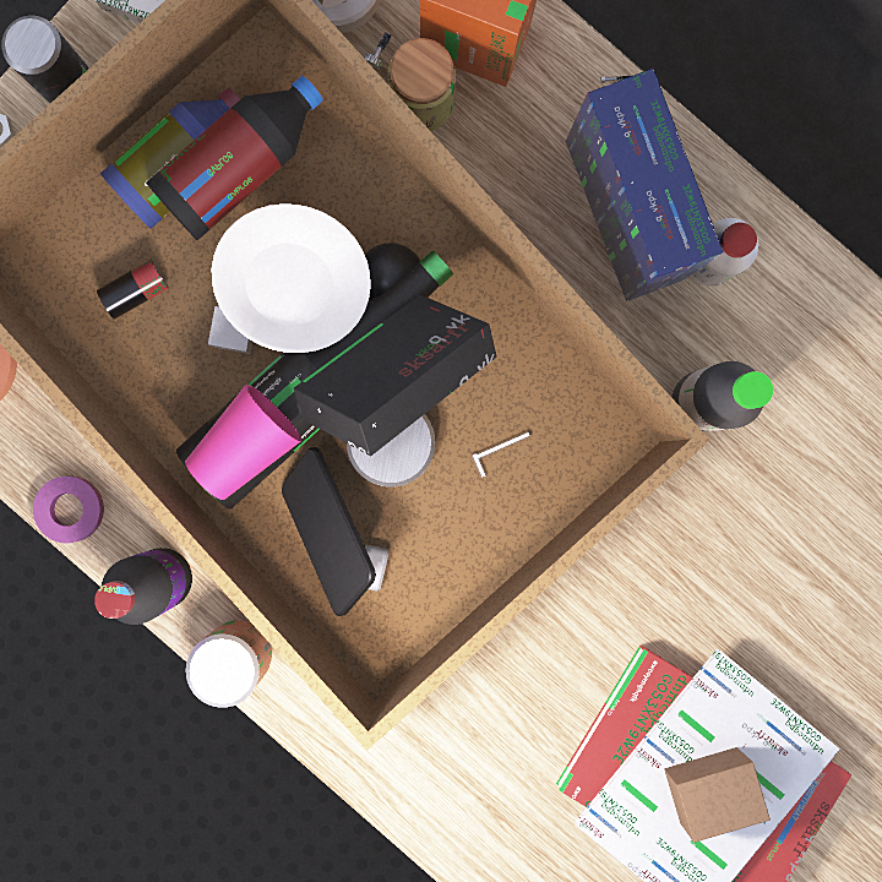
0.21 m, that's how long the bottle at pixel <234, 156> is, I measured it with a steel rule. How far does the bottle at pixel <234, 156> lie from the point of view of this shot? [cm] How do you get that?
Real size: about 21.0 cm (from the question)
Endpoints: (171, 211), (313, 86)
Size in pixels = sqrt((313 - 171)^2 + (211 - 86)^2) = 189 px
Focal length: about 1490 px
Distance from the camera = focal length * real size / size in pixels = 1490 * 21.0 / 189 = 165.6 cm
